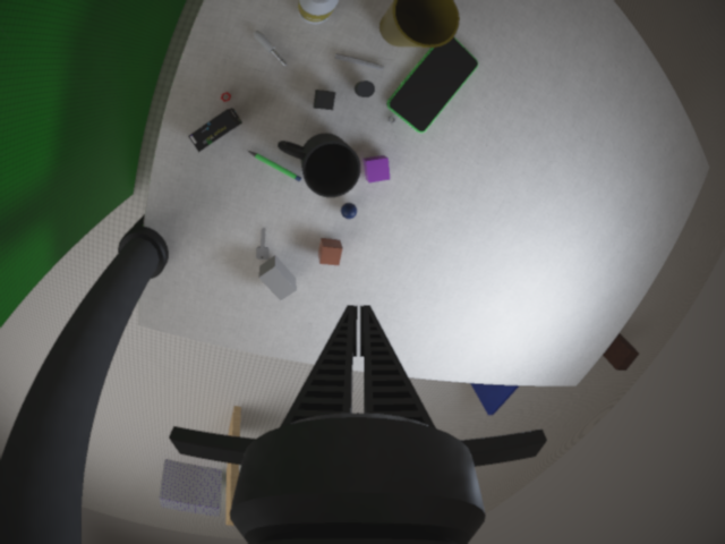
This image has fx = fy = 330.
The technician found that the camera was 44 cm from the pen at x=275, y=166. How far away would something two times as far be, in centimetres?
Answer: 88 cm.
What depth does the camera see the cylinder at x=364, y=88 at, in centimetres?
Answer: 39.3 cm.
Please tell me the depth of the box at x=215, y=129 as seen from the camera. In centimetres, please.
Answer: 35.9 cm.
